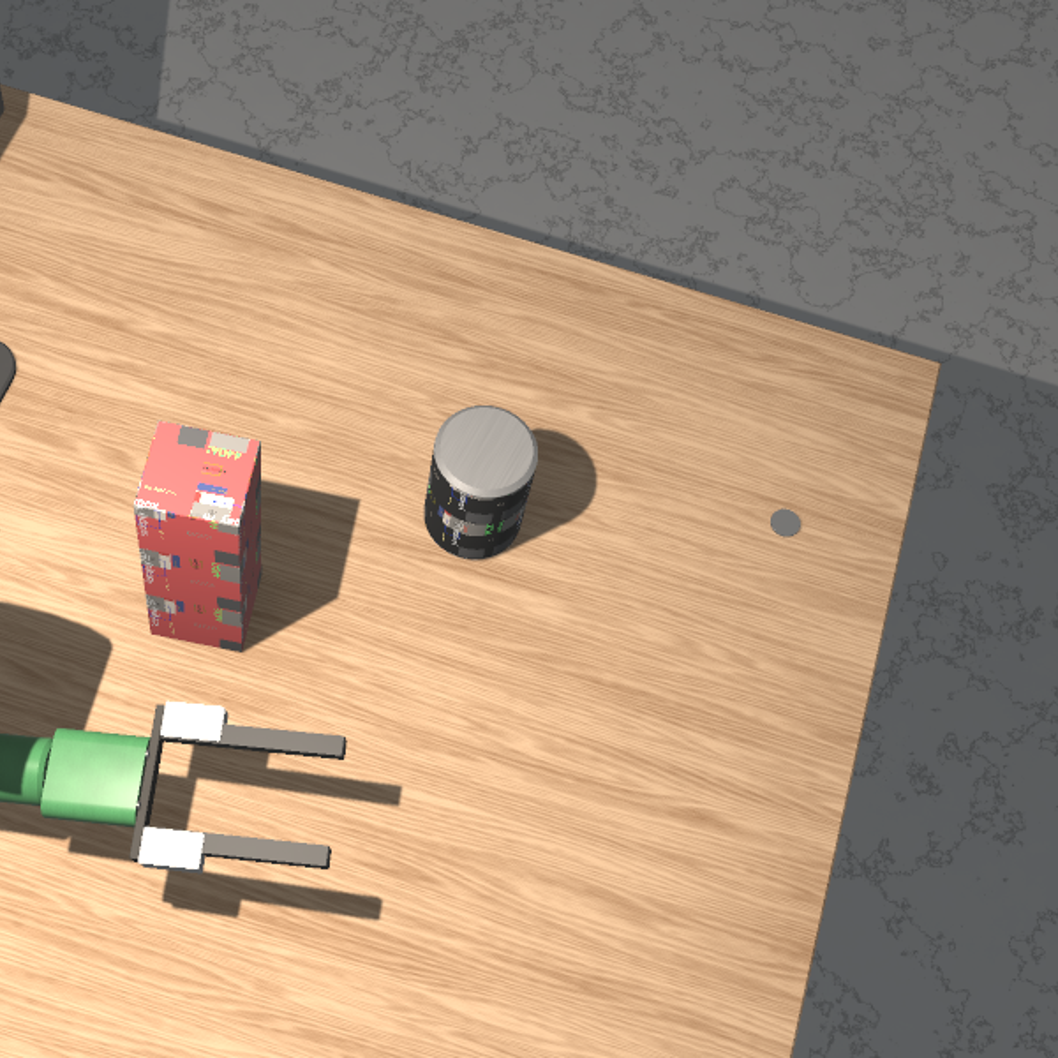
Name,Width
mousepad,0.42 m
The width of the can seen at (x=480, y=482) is 0.07 m.
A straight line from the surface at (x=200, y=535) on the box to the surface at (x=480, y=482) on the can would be 0.22 m long.
